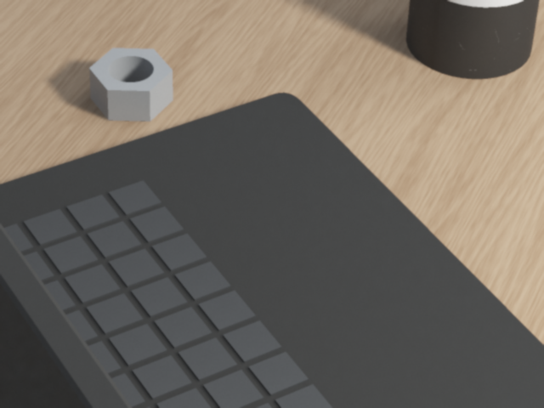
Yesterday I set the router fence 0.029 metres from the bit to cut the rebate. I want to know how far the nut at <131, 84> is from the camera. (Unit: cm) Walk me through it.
Actual size ~ 3.6 cm
Endpoints: (90, 84), (172, 84)
Apparent size = 172 - 90 = 82 px
Focal length ~ 1710 px
Depth = focal length * actual size / apparent size = 1710 * 3.6 / 82 = 75.1 cm
